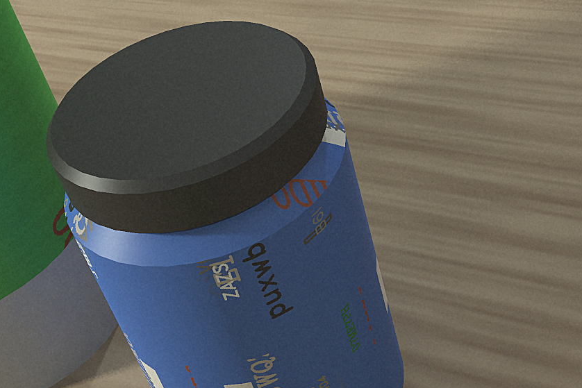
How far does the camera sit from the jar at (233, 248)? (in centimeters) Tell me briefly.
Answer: The depth is 20.6 centimetres.
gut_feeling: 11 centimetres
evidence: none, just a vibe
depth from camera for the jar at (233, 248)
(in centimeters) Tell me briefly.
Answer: 20.6 centimetres, roughly.
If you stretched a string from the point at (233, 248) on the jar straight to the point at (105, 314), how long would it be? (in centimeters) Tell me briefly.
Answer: I get 12.8 centimetres.
